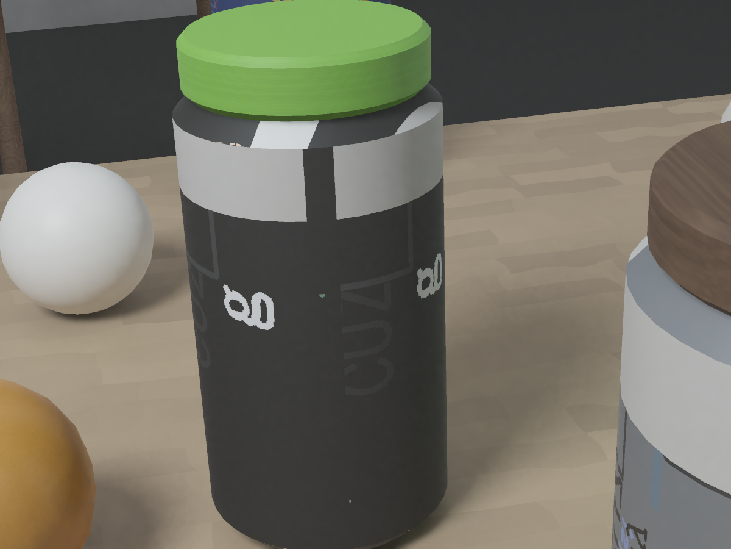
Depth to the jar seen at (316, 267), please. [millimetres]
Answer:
303
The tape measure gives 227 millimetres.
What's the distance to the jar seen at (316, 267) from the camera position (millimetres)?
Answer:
227
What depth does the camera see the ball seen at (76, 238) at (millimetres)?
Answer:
339
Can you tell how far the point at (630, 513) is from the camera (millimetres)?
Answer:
175
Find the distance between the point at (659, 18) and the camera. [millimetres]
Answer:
2578
